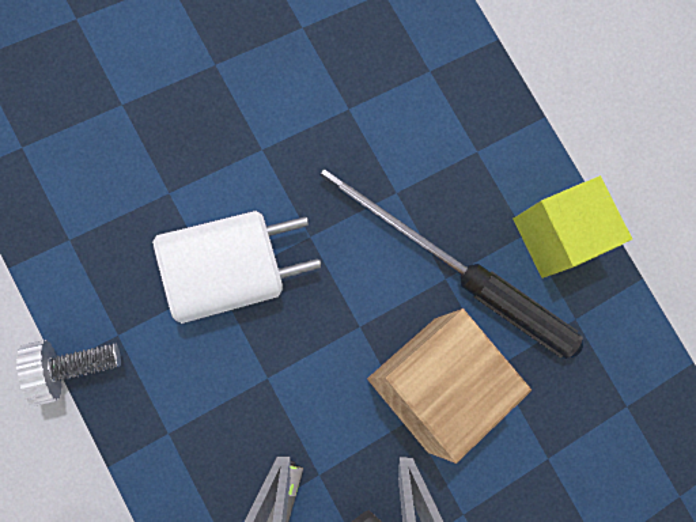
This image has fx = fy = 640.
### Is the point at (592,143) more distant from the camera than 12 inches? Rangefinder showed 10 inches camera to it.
No.

